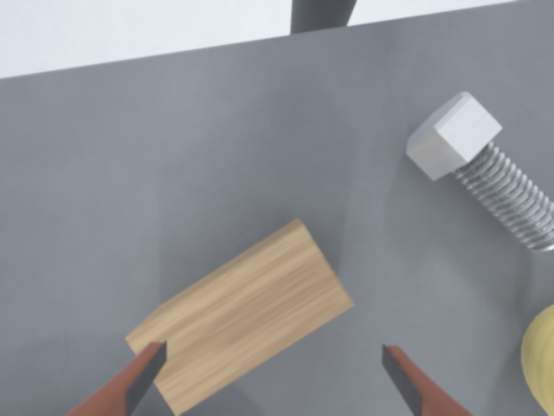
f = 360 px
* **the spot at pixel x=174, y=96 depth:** 17 cm.
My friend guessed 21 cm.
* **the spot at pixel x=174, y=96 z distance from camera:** 17 cm.
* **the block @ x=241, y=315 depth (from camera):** 13 cm.
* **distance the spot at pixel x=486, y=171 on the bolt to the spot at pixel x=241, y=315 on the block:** 11 cm.
